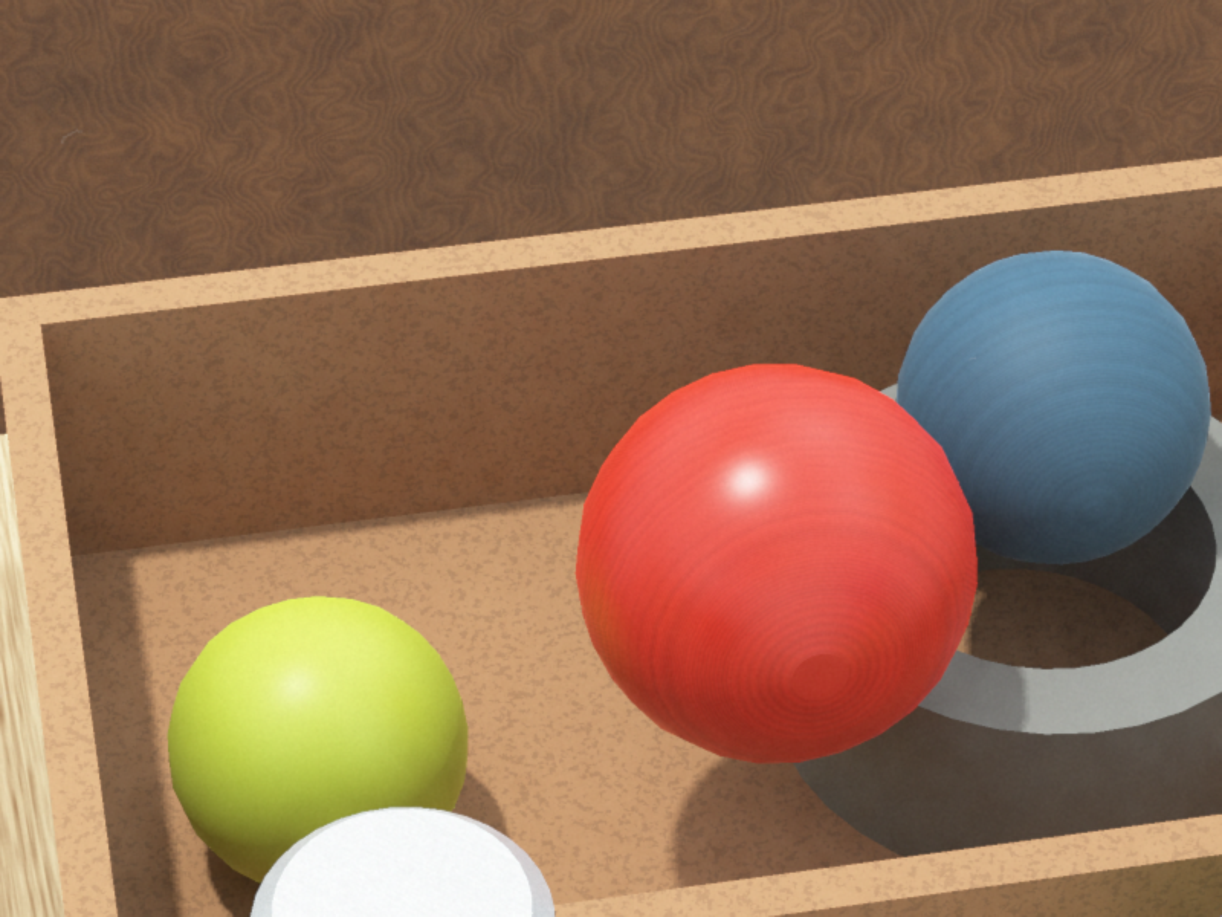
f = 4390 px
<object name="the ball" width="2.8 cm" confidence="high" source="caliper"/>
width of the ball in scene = 2.8 cm
